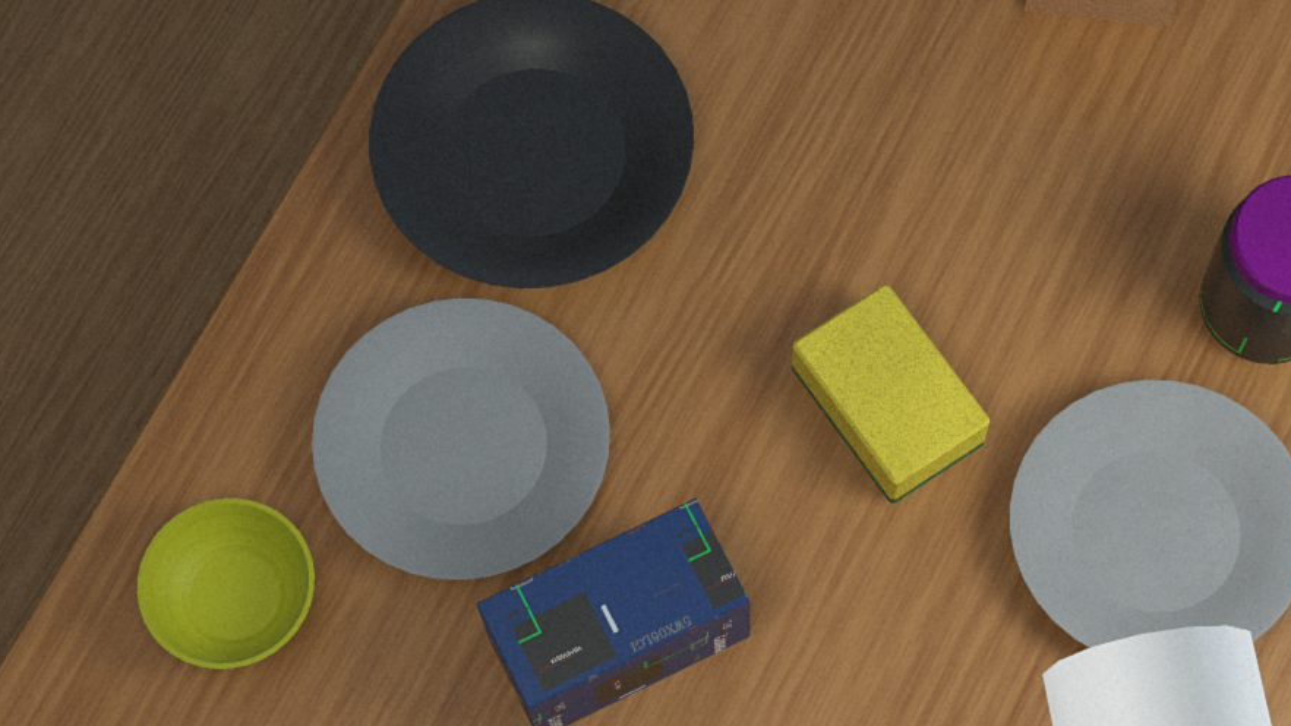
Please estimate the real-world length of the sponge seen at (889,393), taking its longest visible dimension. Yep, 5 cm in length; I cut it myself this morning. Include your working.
Real span = 5.0 cm (your figure)
No estimate is needed, so the answer is 5.0 cm.
